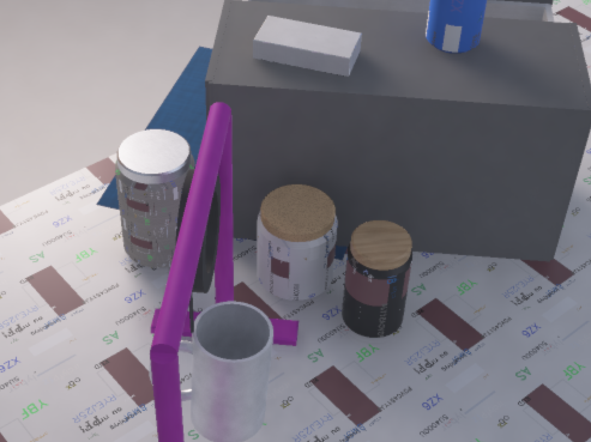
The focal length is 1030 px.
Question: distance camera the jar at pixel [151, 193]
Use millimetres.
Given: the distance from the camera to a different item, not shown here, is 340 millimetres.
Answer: 1119 millimetres

